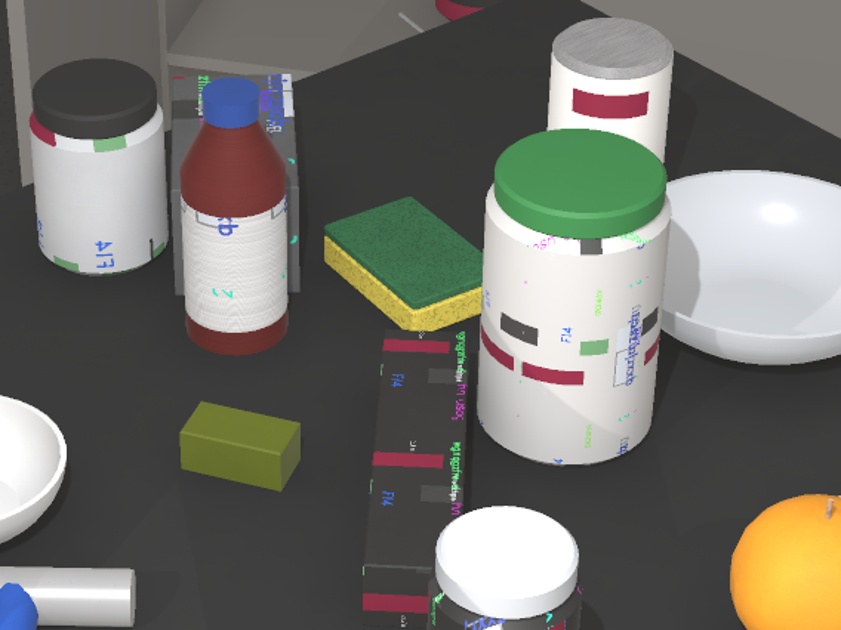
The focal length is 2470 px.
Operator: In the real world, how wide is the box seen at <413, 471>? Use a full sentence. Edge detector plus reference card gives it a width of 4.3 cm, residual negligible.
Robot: The width across the box seen at <413, 471> works out to 4.3 cm.
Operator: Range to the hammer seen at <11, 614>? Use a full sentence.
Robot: The hammer seen at <11, 614> has a depth from the camera of 111.9 cm.
